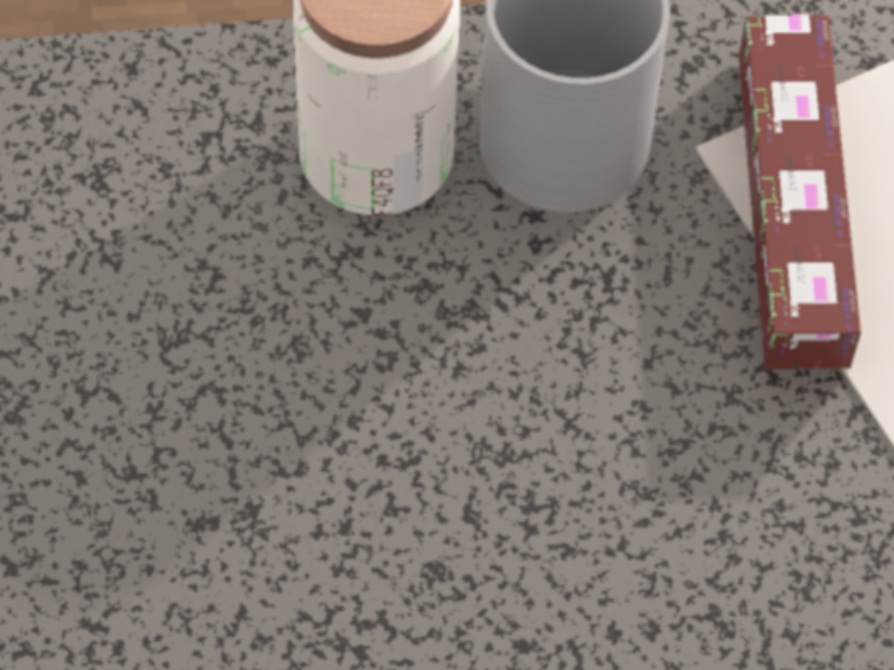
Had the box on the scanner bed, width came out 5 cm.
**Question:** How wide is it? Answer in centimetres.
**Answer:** 5

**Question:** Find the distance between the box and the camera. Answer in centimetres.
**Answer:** 150

